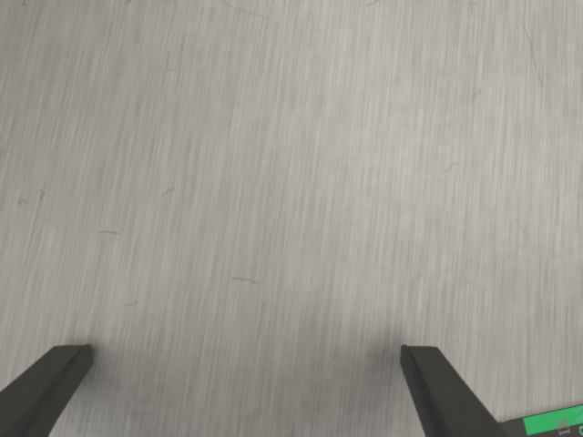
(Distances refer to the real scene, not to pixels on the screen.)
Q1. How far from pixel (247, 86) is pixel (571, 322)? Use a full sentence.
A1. The straight-line distance between pixel (571, 322) and pixel (247, 86) is 10 centimetres.

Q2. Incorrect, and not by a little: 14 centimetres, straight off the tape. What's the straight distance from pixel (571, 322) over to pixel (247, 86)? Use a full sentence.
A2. The straight-line distance between pixel (571, 322) and pixel (247, 86) is 14 centimetres.

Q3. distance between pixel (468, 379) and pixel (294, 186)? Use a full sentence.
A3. From pixel (468, 379) to pixel (294, 186) it is 9 centimetres.

